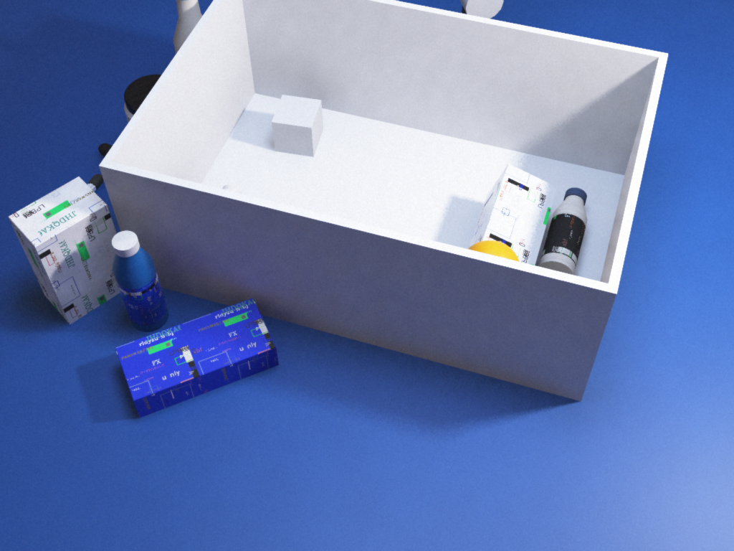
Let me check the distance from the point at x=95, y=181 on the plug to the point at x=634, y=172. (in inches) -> 29.6 inches
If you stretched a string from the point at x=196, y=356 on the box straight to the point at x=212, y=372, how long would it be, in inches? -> 1.1 inches
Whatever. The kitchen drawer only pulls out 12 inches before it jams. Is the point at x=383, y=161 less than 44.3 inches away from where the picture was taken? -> no
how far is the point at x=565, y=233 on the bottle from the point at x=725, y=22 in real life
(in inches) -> 23.9 inches
